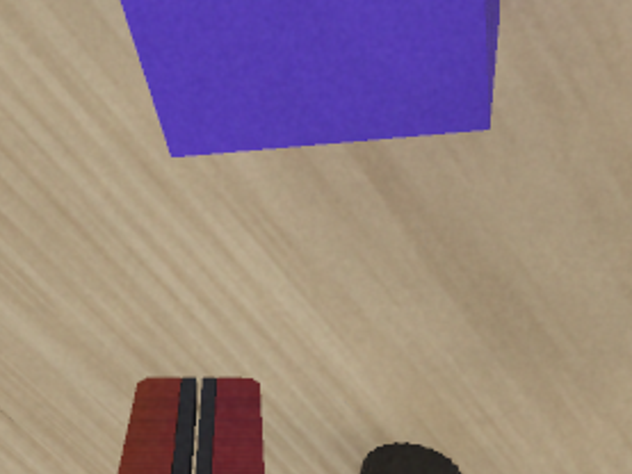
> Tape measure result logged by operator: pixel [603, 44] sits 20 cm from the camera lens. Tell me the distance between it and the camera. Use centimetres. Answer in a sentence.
The depth is 20 cm.
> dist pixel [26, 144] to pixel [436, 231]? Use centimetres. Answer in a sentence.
It comes to 15.4 cm.
